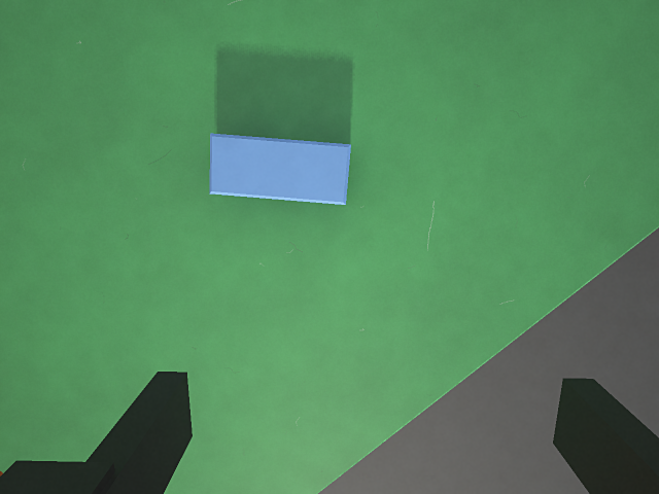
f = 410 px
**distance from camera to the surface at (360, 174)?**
8.4 inches

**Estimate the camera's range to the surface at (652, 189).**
8.3 inches

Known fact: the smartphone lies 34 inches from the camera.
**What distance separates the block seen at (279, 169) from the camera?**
7.7 inches

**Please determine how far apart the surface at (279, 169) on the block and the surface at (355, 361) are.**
4.6 inches

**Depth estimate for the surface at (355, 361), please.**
9.3 inches

